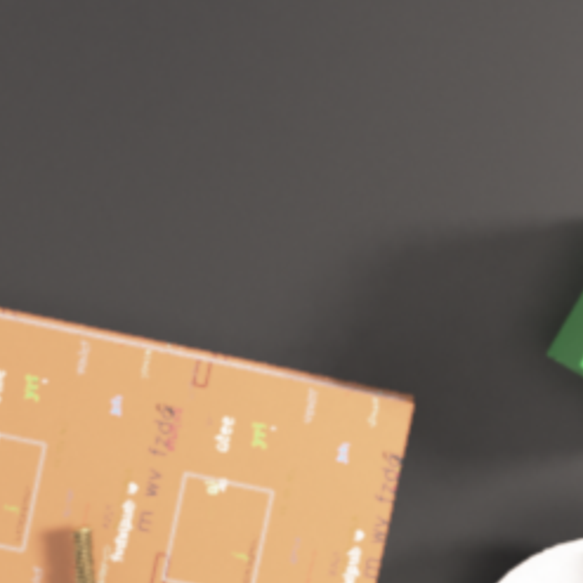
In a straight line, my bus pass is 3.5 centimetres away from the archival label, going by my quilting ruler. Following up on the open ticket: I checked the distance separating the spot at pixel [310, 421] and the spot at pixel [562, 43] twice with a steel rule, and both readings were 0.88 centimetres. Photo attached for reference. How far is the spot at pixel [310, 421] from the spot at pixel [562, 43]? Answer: It looks closer to 14.8 centimetres, so I'd double-check that 0.88 centimetres.
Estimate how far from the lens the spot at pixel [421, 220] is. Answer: 28 centimetres
